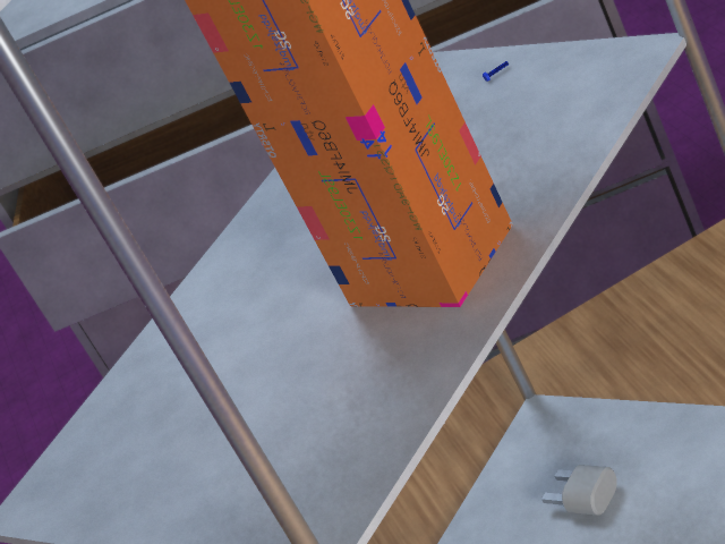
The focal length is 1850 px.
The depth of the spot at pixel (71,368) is 11 feet.
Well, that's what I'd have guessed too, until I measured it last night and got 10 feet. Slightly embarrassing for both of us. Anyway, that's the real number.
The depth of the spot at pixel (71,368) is 10 feet.
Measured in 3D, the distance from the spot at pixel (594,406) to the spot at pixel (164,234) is 3 feet.
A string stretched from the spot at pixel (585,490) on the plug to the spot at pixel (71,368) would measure 6 feet.
